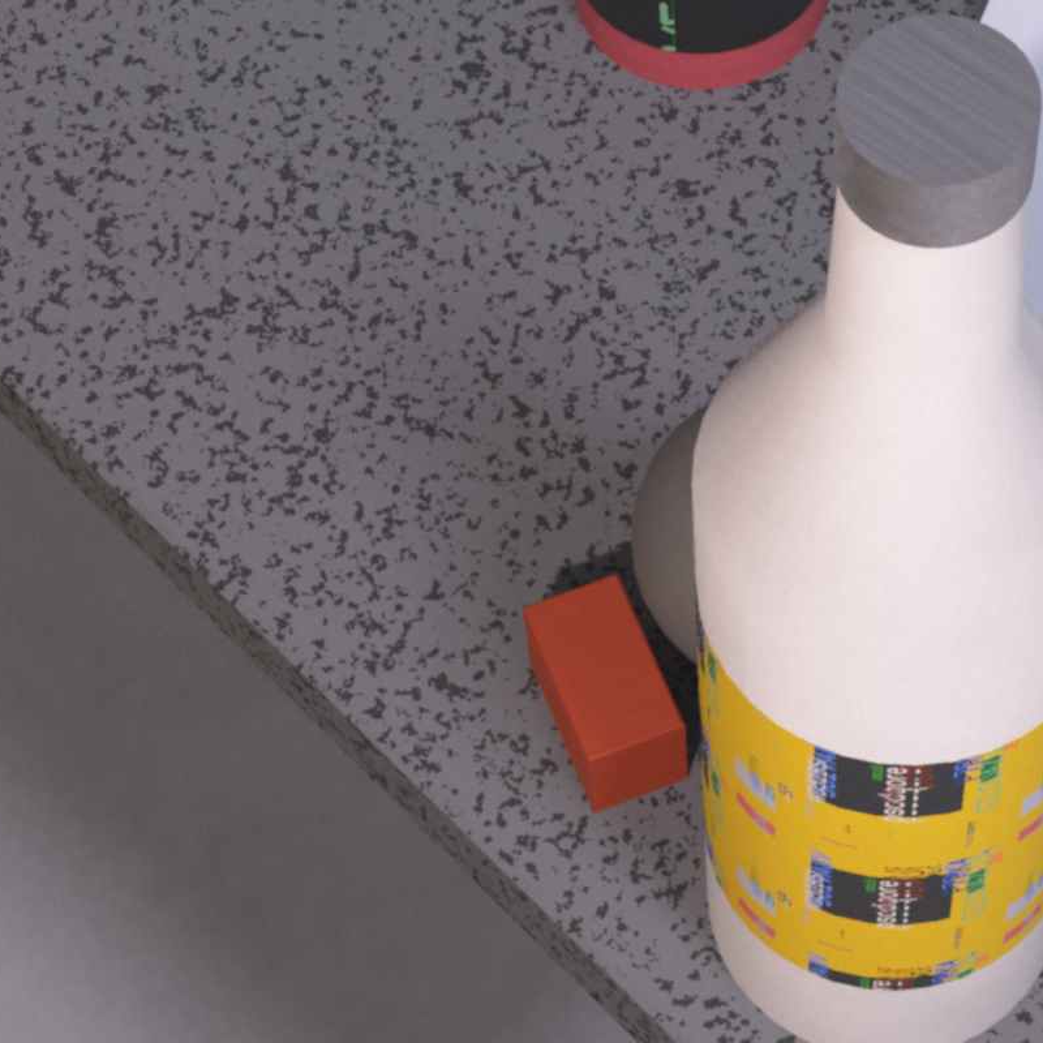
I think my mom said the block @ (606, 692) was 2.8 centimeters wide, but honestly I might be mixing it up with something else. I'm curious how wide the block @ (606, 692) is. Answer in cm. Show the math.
Depth ~ 81.6 cm
Endpoints: (552, 715), (659, 670)
Apparent size = sqrt((659 - 552)**2 + (715 - 670)**2) = 116 px
Focal length ~ 3810 px
Physical size = depth * apparent size / focal length = 81.6 * 116 / 3810 = 2.5 cm
